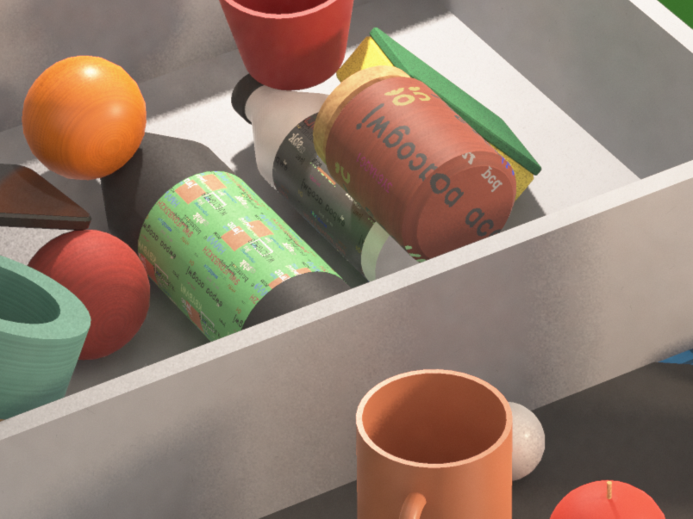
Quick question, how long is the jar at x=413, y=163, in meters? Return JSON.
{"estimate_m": 0.12}
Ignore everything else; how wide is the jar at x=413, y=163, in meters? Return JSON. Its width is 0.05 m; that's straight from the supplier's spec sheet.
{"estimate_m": 0.05}
